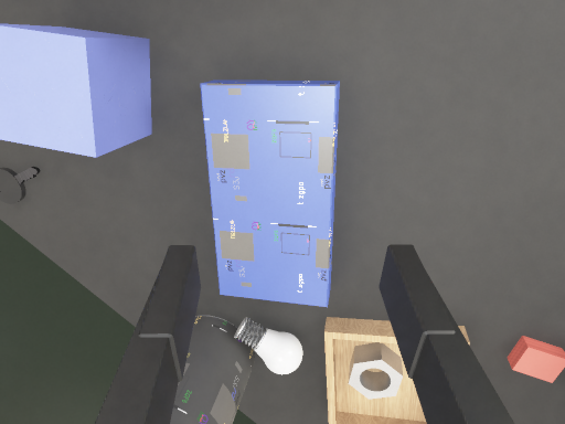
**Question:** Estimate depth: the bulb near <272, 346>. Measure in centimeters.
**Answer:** About 26 cm.

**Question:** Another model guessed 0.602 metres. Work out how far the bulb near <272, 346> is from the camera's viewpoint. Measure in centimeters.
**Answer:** About 26 cm.

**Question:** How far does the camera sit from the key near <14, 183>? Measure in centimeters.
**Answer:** About 27.3 cm.

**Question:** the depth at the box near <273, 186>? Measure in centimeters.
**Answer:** About 21.3 cm.

